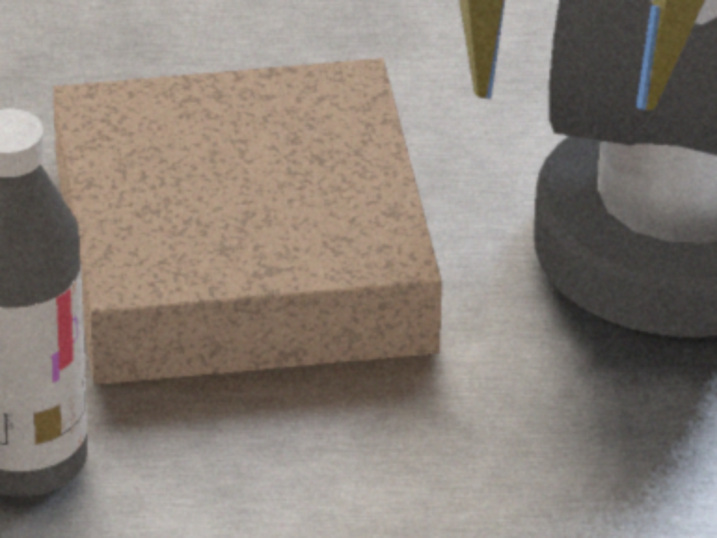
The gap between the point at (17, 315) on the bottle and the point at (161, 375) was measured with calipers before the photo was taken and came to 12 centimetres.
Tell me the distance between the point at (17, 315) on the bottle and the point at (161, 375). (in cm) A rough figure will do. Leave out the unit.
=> 12
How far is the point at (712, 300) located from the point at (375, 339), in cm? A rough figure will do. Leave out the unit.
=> 13
